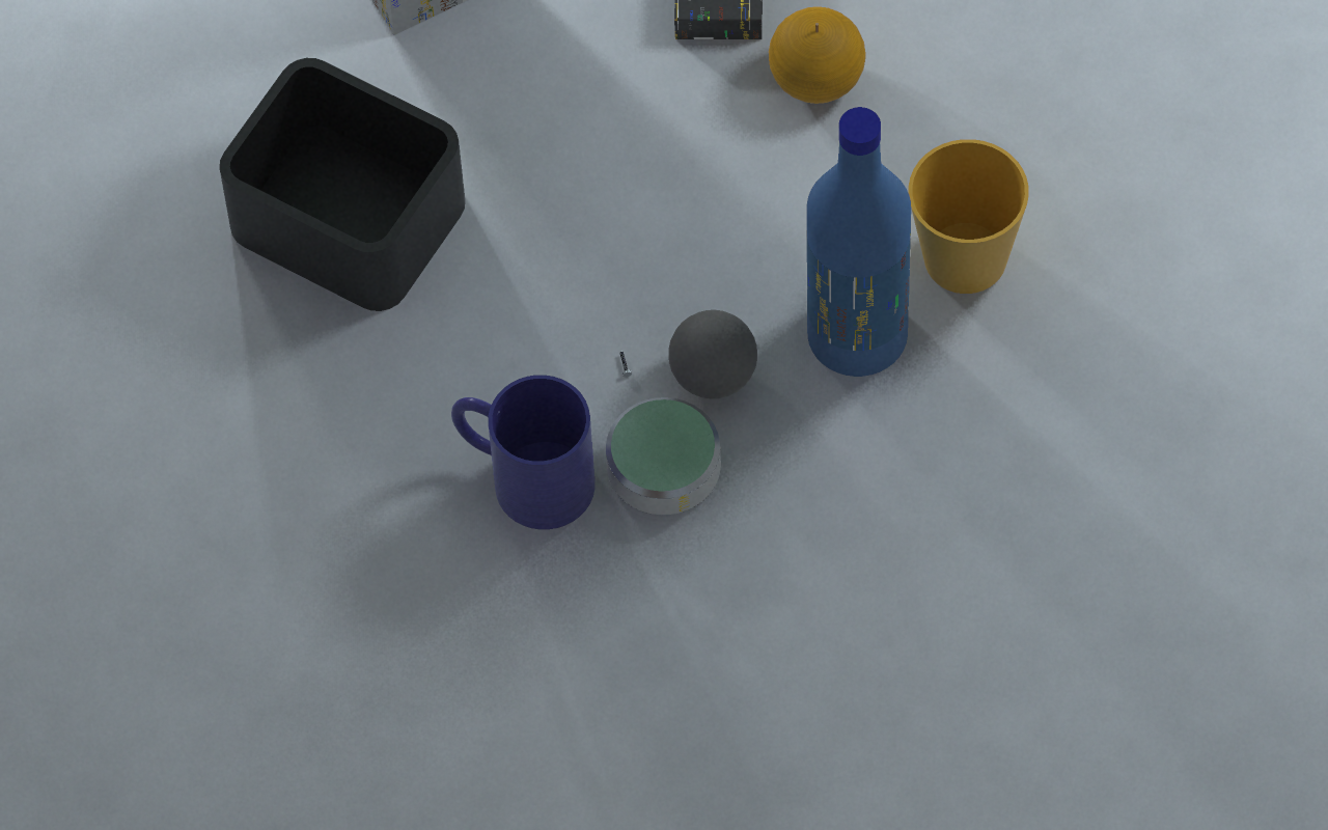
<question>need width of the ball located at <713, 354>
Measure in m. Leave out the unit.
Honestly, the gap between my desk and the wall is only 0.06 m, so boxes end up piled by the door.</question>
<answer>0.06</answer>
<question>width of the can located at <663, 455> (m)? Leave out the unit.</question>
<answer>0.08</answer>
